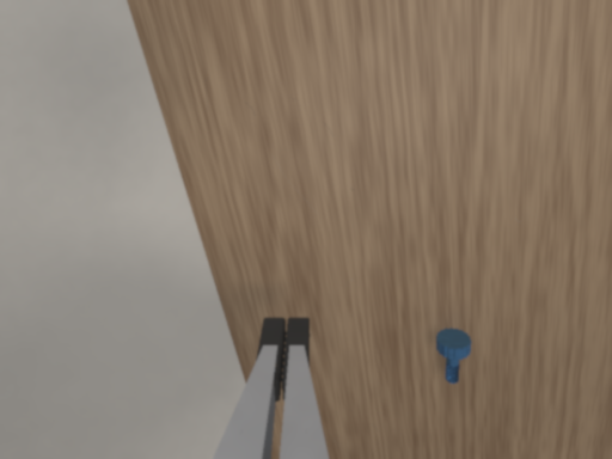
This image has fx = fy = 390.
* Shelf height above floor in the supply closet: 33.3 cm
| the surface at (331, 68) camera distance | 13.9 cm |
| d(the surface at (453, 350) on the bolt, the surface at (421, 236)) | 5.1 cm |
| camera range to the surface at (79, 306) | 18.6 cm |
